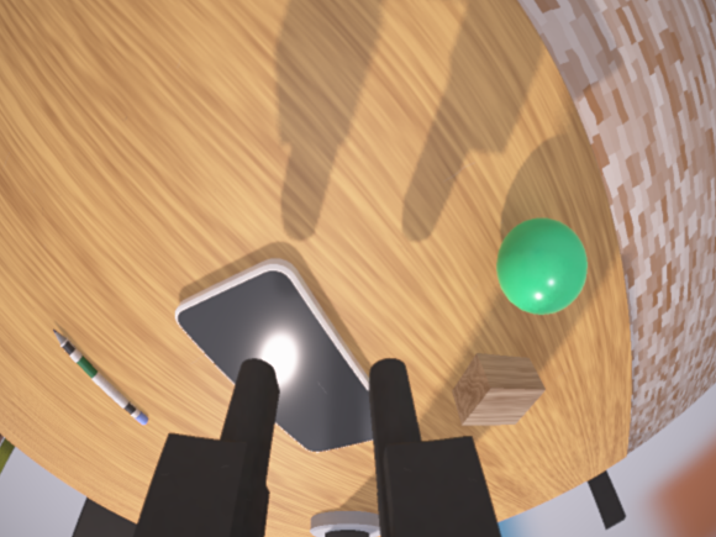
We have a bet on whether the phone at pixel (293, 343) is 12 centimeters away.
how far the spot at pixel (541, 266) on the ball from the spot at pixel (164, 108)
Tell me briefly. That's roughly 15.4 centimeters.
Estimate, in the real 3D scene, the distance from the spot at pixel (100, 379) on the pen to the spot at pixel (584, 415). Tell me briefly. 39.9 centimeters or so.
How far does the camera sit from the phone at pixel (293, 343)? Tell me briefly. 15.3 centimeters.
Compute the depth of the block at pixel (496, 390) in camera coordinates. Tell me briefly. About 15.2 centimeters from the camera.
